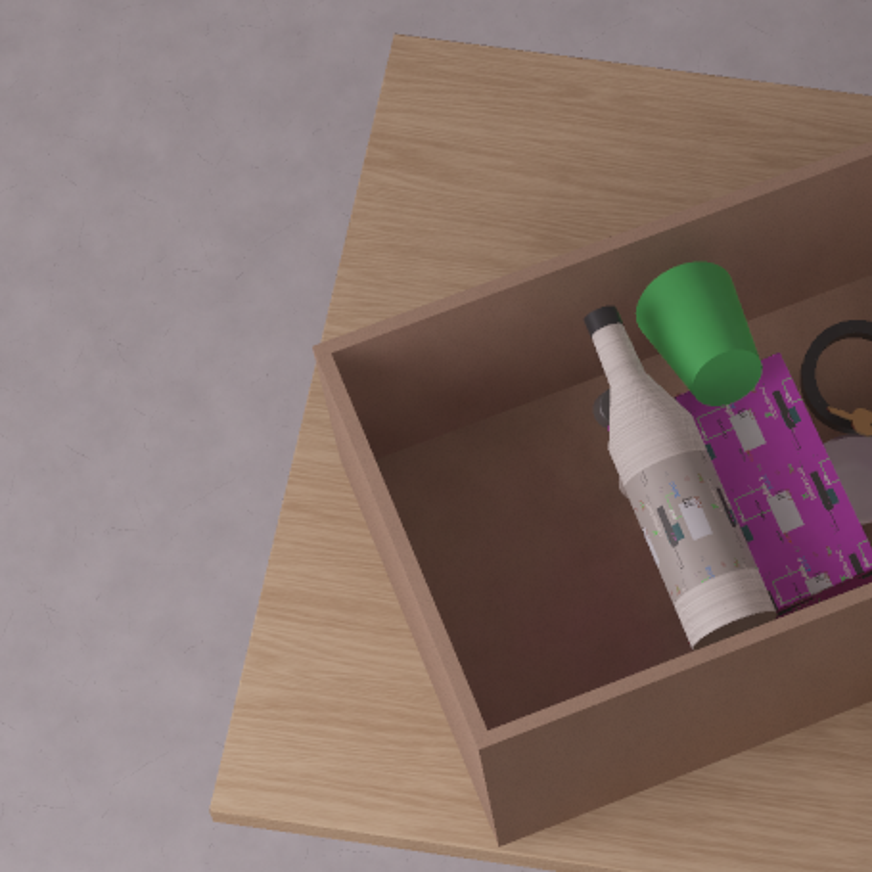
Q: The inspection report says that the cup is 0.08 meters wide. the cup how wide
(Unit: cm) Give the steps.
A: Real size = 8.0 cm (given)
There's nothing to calculate: the width is 8.0 cm.
